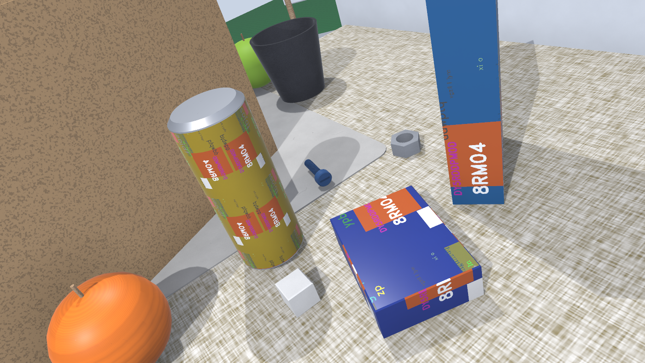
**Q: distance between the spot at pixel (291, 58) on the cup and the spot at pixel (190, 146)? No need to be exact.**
0.29m.

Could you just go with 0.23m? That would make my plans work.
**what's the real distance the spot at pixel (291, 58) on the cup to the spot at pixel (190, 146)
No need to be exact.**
0.29m.

